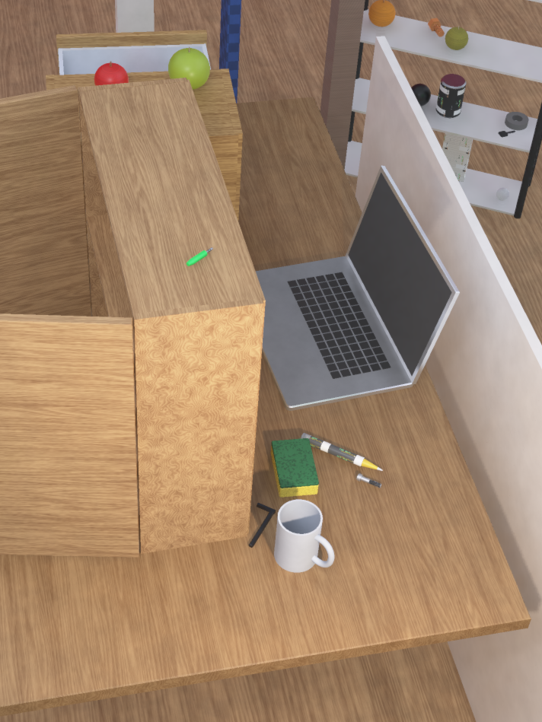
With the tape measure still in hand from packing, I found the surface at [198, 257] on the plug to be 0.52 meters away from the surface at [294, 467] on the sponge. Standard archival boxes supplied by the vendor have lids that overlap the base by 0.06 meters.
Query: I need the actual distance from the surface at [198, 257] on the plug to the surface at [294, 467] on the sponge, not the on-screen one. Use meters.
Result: 0.52 meters
